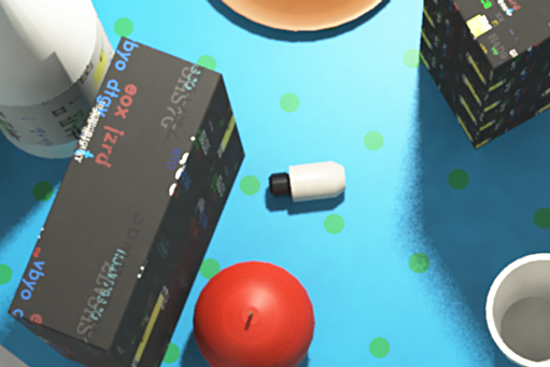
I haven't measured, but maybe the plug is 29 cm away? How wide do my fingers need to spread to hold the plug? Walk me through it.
Distance from the camera ≈ 141.3 cm
Endpoints: (304, 165), (308, 199)
Size in pixels = √((308 - 304)² + (199 - 165)²) = 34 px
Focal length ≈ 2250 px
Real size = distance from the camera · size in pixels / focal length = 141.3 · 34 / 2250 = 2.1 cm
